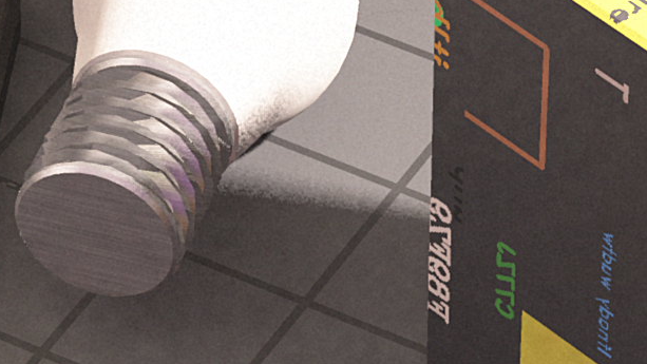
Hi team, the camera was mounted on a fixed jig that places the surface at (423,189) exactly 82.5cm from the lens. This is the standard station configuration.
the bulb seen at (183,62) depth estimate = 79.8cm.
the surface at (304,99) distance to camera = 81.8cm.
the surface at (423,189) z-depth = 82.5cm.
